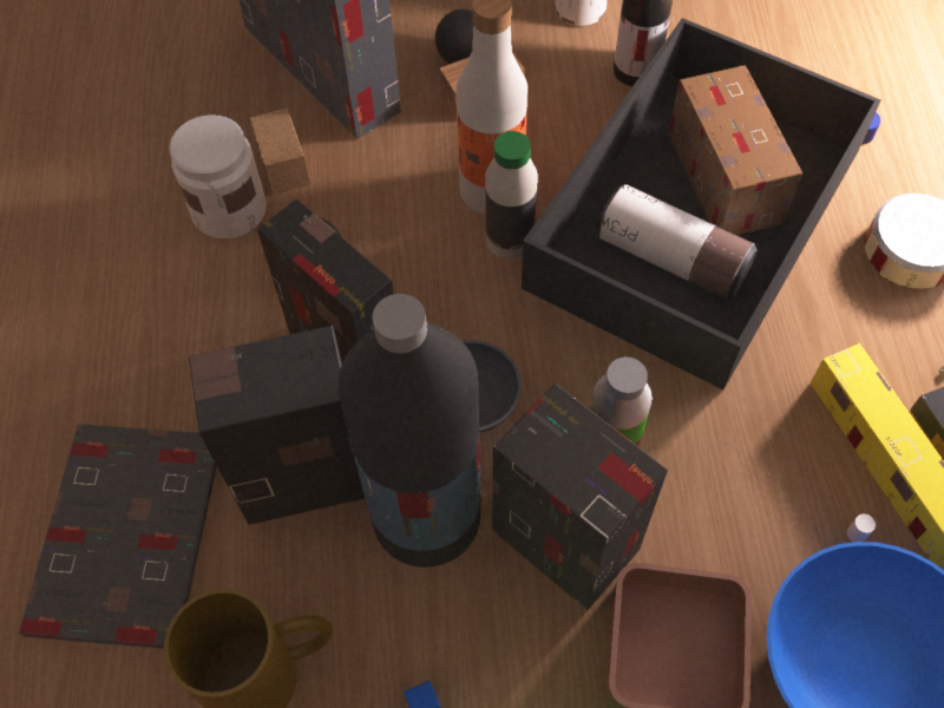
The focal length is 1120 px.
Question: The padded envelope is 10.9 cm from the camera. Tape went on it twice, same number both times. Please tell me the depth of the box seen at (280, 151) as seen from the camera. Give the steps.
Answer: True span: about 7.4 cm
Edges: (268, 113), (293, 189)
Apparent span = sqrt((293 - 268)^2 + (189 - 113)^2) = 80 px
Distance from the camera = focal length * true span / apparent span = 1120 * 7.4 / 80 = 103.6 cm
